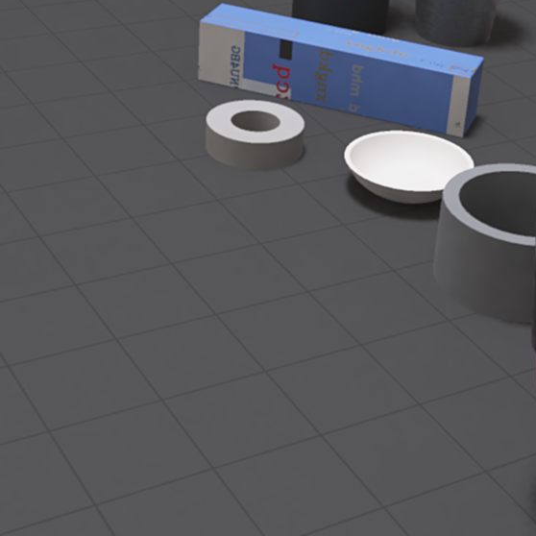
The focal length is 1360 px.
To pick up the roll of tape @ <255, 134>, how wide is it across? 6.1 cm
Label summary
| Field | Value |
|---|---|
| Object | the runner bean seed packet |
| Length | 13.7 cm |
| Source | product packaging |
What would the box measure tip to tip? 19.9 cm
